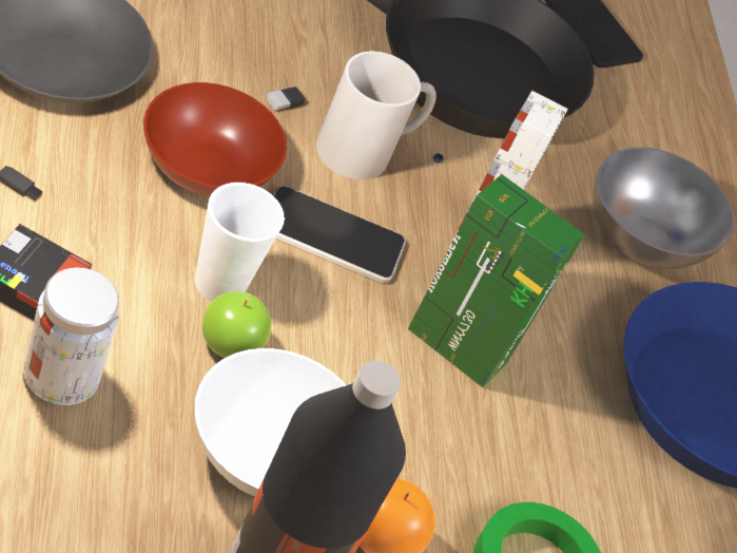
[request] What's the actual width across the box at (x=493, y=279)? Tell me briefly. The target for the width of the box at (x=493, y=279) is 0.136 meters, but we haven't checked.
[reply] The width of the box at (x=493, y=279) is 0.097 meters.
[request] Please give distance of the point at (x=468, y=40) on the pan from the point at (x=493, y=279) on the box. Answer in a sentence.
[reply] The point at (x=468, y=40) on the pan and the point at (x=493, y=279) on the box are 0.489 meters apart.
